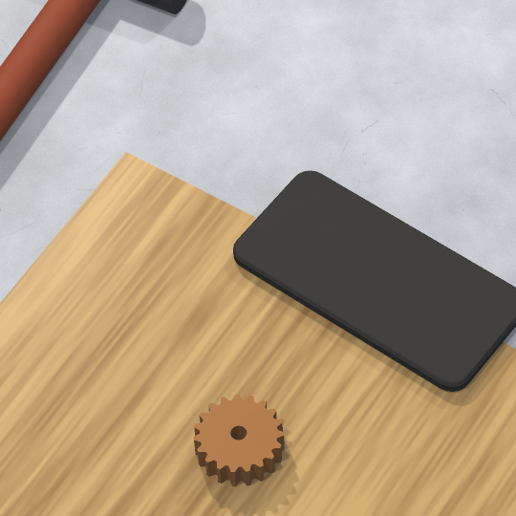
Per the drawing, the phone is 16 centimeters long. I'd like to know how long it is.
16 centimeters
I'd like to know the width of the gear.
~5 centimeters
